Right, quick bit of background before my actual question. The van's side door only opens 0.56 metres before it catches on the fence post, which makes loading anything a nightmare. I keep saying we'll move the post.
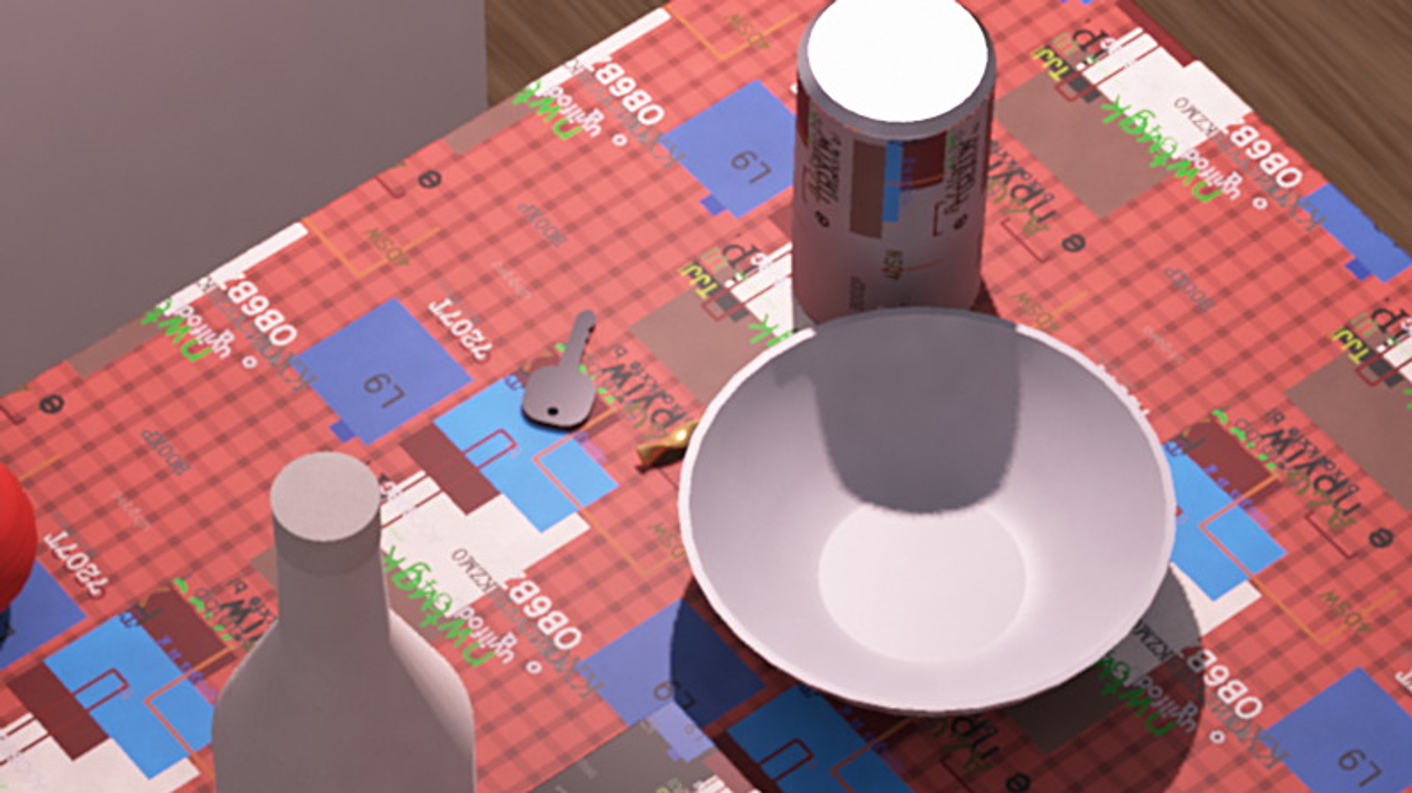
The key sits 2 metres from the camera.
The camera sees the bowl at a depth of 2 metres.
